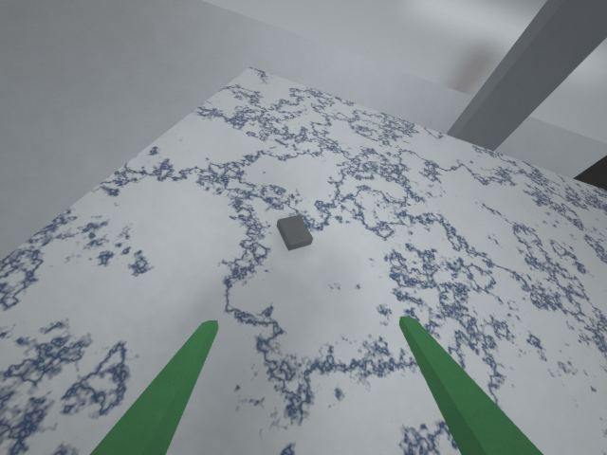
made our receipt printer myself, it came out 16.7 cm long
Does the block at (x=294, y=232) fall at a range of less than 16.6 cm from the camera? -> no
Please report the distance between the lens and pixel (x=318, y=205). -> 25.5 cm
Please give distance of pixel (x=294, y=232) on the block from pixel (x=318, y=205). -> 6 cm
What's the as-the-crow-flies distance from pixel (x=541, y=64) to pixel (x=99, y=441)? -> 299.9 cm
